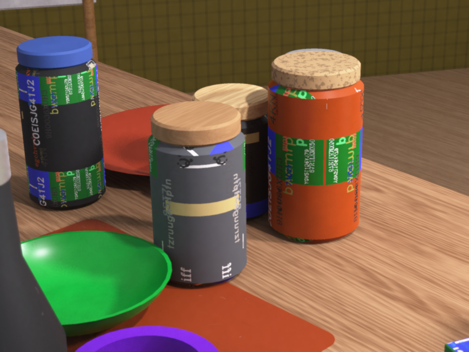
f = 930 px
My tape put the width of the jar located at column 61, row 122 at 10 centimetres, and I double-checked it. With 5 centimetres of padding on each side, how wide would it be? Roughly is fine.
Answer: 20 centimetres
